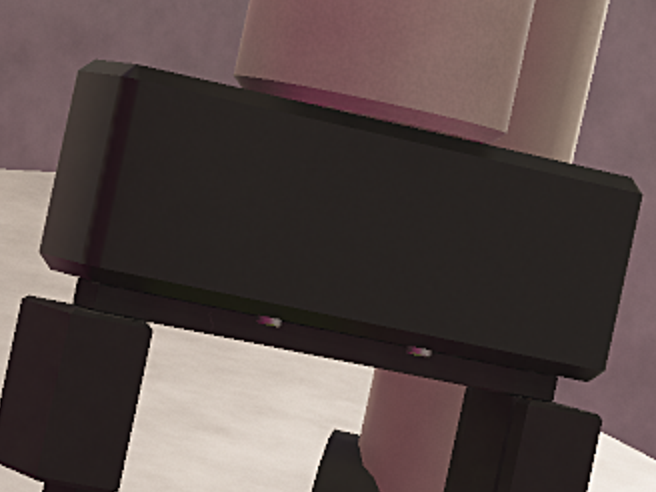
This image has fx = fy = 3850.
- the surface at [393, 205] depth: 781 mm
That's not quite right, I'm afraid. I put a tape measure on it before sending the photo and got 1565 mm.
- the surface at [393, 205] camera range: 1565 mm
